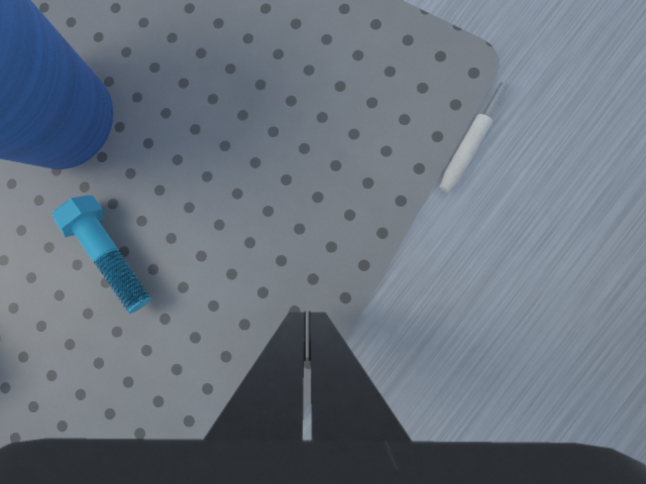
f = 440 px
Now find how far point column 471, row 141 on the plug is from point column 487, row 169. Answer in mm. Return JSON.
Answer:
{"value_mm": 16}
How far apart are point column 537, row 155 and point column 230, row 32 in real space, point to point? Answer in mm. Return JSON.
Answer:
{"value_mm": 153}
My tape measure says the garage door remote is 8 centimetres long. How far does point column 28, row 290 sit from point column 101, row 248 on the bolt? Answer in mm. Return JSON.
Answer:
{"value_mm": 50}
